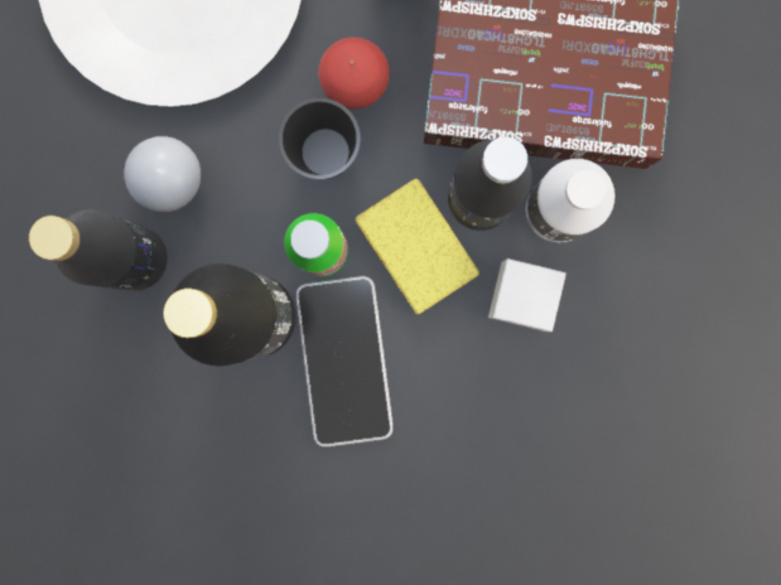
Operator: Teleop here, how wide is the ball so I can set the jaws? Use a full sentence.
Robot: The physical width of the ball comes out to 63 mm.
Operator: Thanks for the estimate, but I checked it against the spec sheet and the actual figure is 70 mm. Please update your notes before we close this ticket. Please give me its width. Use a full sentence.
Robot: The true width of the ball is 70 mm.
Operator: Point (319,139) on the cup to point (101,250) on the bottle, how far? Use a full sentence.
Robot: Going straight from point (319,139) on the cup to point (101,250) on the bottle covers 279 mm.
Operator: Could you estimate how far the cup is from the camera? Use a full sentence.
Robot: Measured from the camera, the cup is 1065 mm away.
